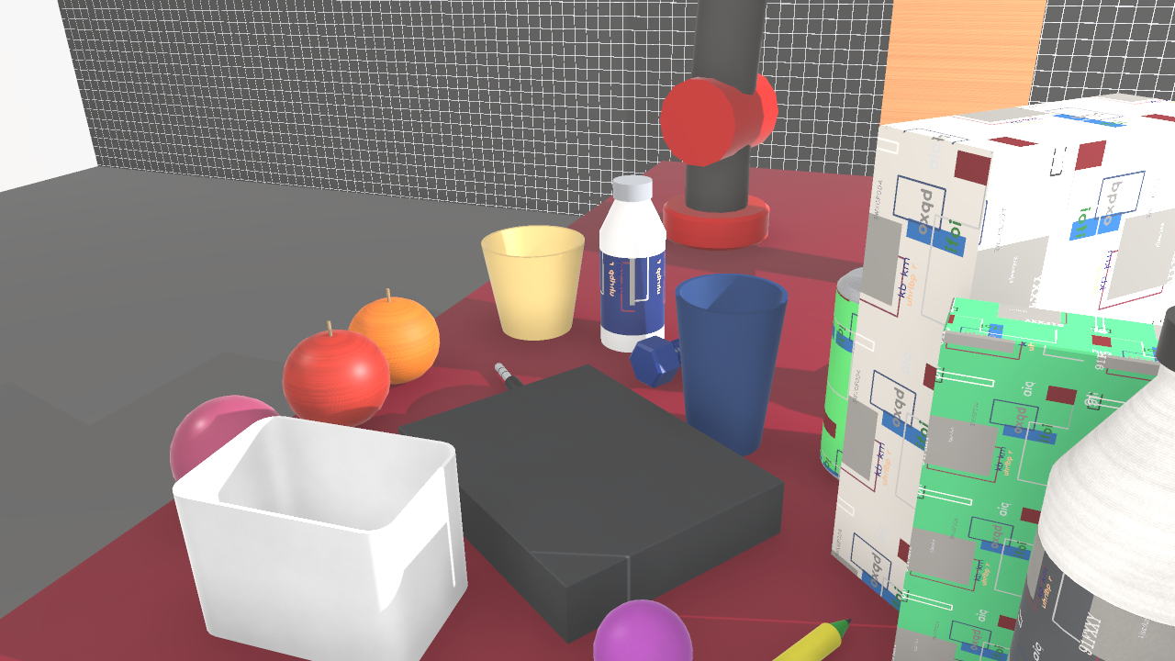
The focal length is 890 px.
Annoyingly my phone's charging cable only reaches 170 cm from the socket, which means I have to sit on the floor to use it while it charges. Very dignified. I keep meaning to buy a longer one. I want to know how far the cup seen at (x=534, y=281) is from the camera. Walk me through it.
Real size ≈ 6.9 cm
Edge pixels: (491, 282), (577, 282)
Apparent size = 577 - 491 = 86 px
Distance = focal length * real size / apparent size = 890 * 6.9 / 86 = 71.4 cm
